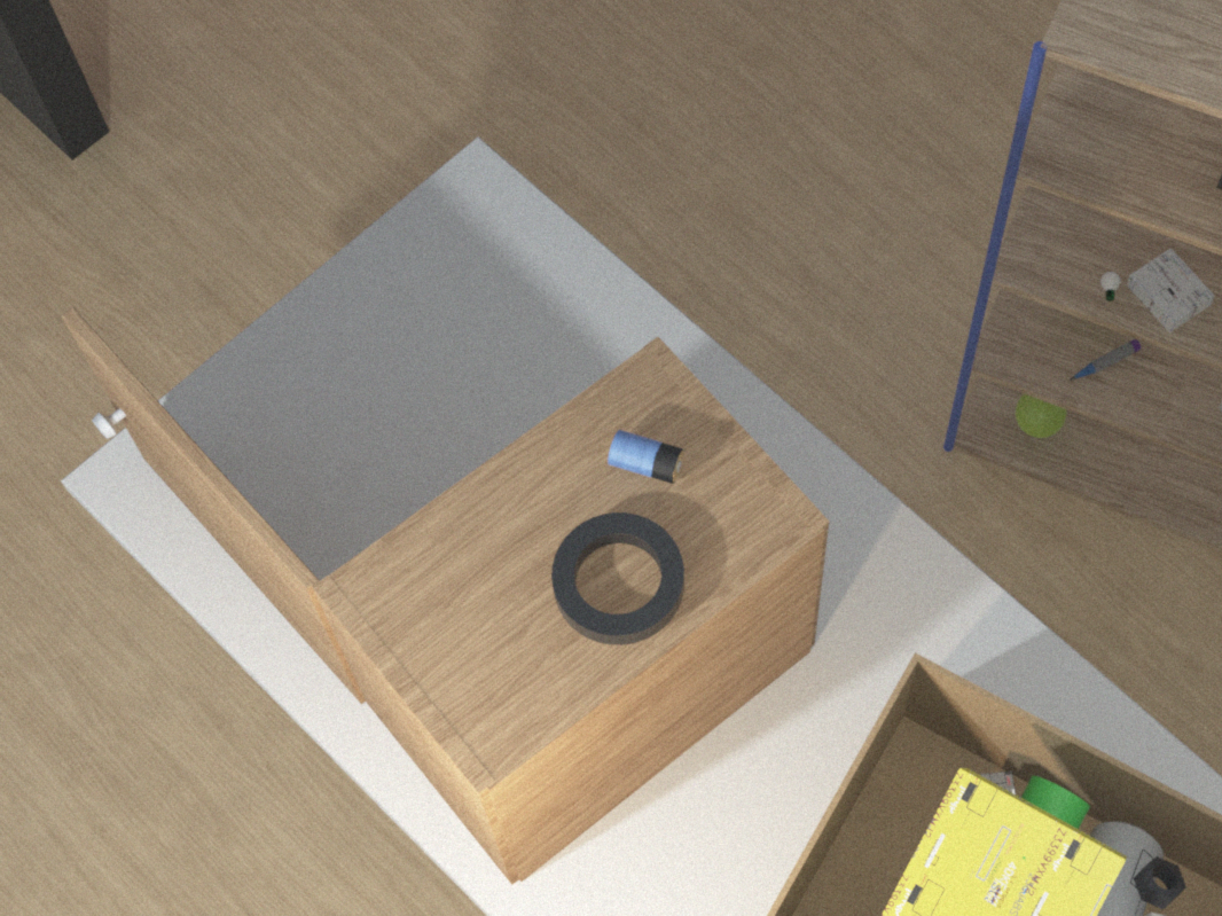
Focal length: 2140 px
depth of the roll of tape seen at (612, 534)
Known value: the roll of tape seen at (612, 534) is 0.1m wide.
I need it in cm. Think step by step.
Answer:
Physical size = 10.0 cm (as stated)
Endpoints: (551, 578), (683, 578)
Apparent size = 683 - 551 = 132 px
Distance from the camera = focal length × physical size / apparent size = 2140 × 10.0 / 132 = 162.1 cm
